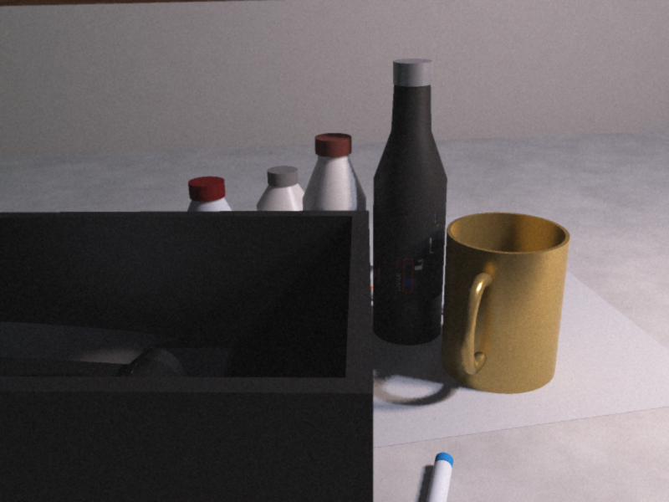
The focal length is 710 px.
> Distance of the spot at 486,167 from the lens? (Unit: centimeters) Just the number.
112.7
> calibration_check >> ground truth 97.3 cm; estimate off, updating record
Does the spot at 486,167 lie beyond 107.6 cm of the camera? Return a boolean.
False
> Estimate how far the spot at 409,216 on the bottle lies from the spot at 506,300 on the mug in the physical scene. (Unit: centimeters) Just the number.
9.1
